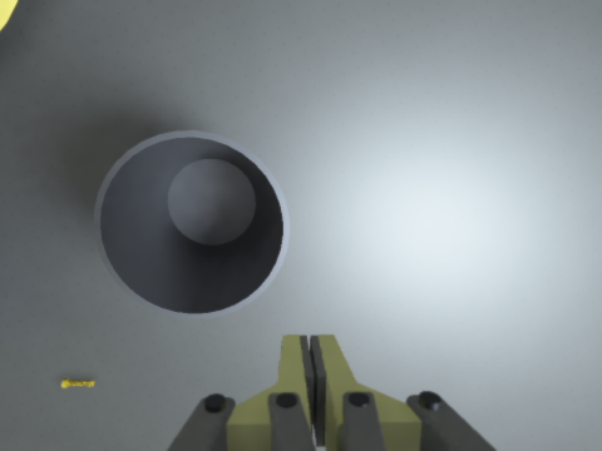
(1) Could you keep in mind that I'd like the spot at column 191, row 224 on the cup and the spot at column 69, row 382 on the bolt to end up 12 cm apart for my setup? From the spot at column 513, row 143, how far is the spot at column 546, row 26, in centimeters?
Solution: 7.4 centimeters
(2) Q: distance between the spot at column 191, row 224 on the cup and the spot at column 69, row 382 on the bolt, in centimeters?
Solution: 14.9 centimeters
